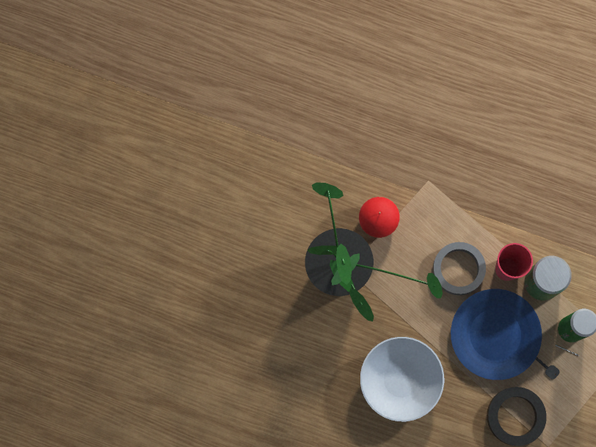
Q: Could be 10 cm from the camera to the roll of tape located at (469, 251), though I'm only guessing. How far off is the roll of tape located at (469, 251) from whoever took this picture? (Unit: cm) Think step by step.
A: Physical span ≈ 10.4 cm
Edges: (433, 268), (485, 268)
Apparent span = 485 - 433 = 52 px
Focal length ≈ 1080 px
Depth = focal length × physical span / apparent span = 1080 × 10.4 / 52 = 216.0 cm
